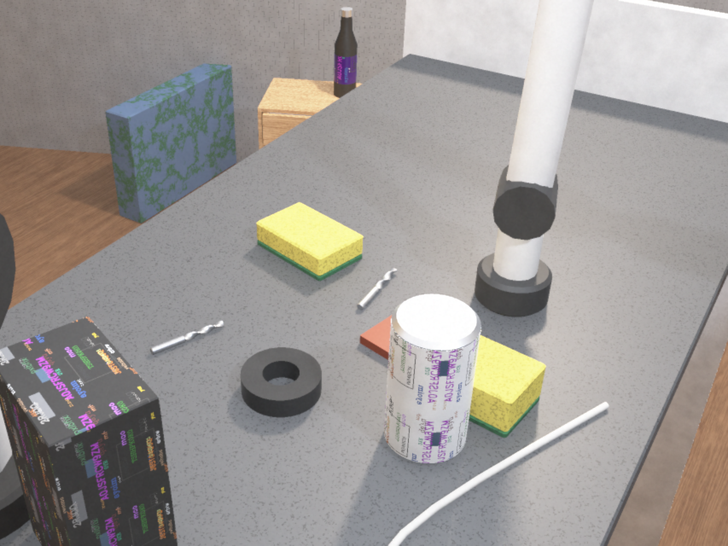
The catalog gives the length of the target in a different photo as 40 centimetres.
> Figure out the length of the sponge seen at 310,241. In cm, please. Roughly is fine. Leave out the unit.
11
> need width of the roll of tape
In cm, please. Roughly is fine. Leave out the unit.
7
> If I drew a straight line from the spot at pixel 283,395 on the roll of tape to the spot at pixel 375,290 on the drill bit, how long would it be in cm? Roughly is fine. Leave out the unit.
19
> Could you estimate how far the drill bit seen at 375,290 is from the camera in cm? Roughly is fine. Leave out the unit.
87
